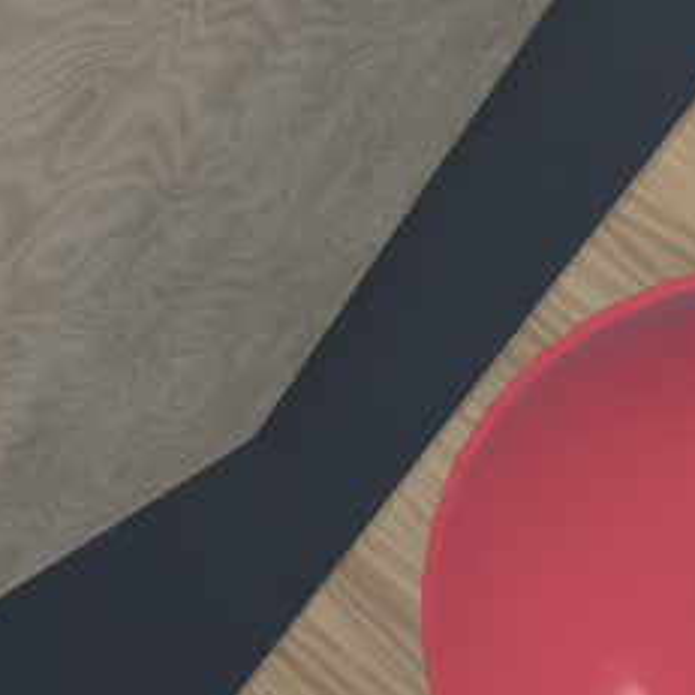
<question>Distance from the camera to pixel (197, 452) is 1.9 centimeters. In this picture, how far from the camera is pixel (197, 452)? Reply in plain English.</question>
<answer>About 104 centimeters, going by the photo. Is 1.9 centimeters a typo?</answer>
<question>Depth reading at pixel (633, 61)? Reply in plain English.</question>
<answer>That's 93.6 centimeters.</answer>
